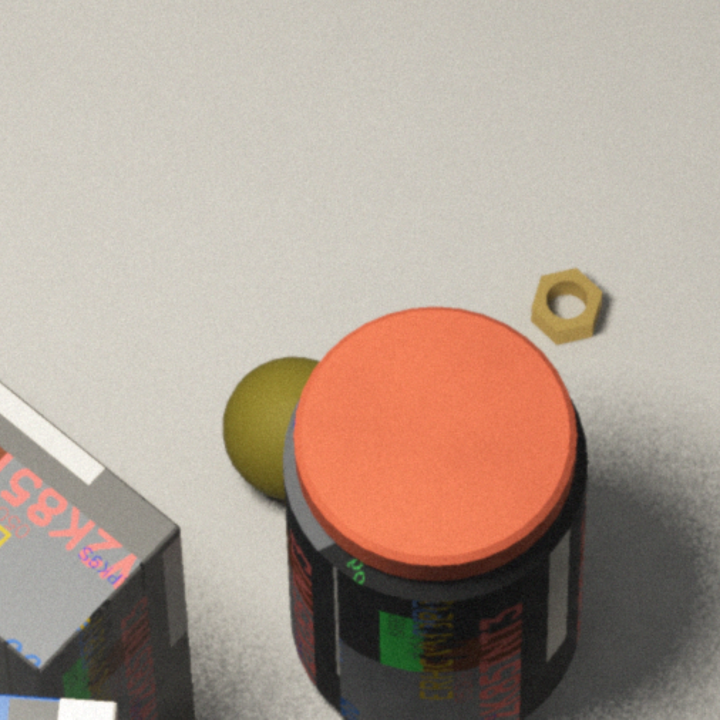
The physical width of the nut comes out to 0.02 metres.
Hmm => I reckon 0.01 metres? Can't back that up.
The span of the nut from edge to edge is 0.02 metres.
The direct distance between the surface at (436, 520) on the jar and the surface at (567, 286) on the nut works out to 0.19 metres.
